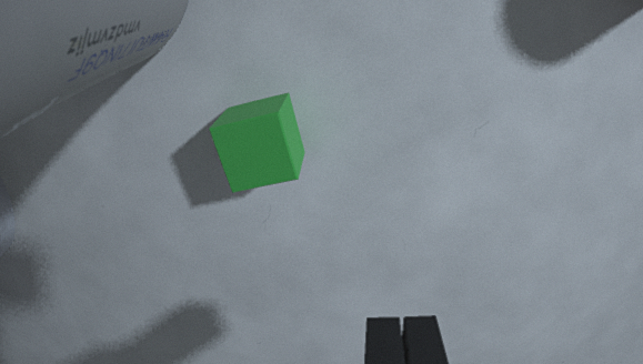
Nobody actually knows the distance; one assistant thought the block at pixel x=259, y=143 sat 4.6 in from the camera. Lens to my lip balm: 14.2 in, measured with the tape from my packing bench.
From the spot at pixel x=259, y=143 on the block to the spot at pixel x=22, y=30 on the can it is 3.6 in.
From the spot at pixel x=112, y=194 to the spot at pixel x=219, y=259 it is 2.5 in.
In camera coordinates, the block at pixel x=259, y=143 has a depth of 5.5 in.
